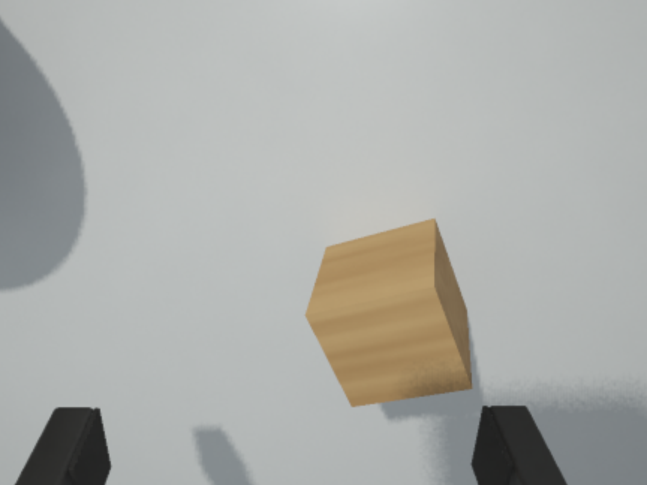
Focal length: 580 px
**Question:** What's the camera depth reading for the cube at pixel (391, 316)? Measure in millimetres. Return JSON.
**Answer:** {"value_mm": 101}

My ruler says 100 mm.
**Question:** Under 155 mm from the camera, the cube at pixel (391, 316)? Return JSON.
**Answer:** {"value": true}

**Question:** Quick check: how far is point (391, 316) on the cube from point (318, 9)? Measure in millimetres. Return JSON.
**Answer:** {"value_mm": 54}

